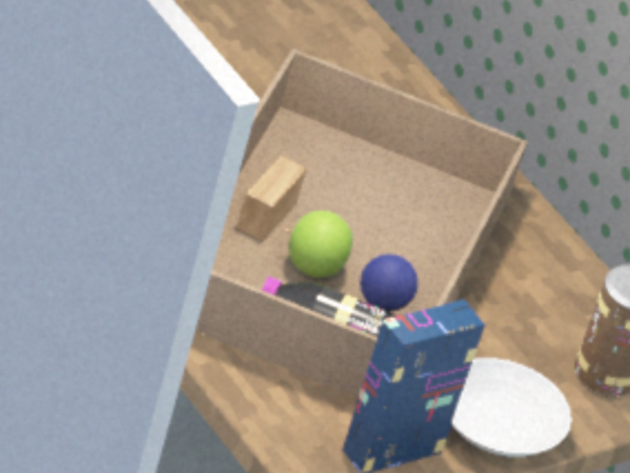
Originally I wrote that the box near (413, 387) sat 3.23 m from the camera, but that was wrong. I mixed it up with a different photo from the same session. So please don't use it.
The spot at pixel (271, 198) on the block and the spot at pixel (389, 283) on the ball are 0.17 m apart.
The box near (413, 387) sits 3.72 m from the camera.
